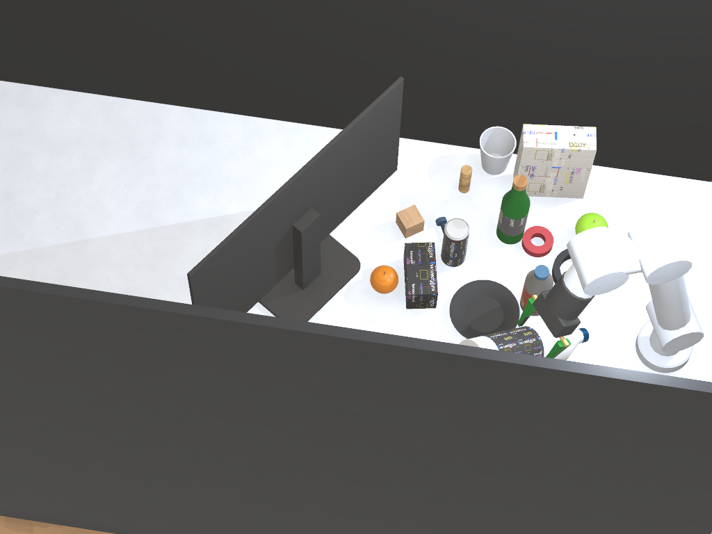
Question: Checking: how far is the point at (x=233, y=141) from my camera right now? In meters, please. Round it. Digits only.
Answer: 3.9

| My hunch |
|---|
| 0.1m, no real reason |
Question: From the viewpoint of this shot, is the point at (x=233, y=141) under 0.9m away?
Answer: Nope.

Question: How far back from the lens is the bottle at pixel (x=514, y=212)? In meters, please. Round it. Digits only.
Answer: 3.6

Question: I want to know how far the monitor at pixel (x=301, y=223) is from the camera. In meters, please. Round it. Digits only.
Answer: 3.4

